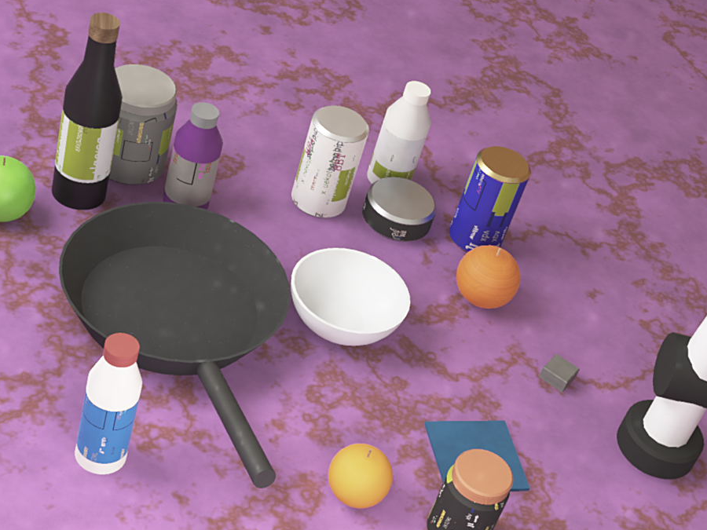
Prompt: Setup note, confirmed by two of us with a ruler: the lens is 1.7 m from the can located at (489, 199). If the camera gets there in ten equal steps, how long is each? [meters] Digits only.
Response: 0.17

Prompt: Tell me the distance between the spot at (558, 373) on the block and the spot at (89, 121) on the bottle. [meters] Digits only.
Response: 0.58

